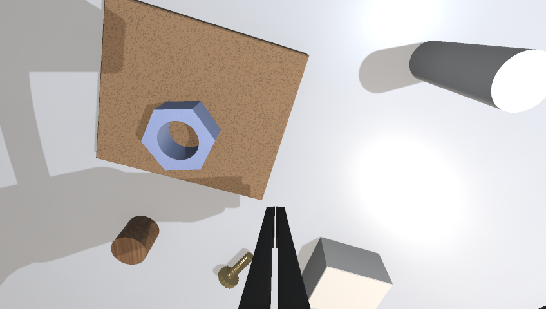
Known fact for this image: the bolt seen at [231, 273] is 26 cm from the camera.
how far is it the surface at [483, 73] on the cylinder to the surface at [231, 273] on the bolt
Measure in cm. roughly 23.3 cm
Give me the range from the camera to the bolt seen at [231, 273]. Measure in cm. 26 cm
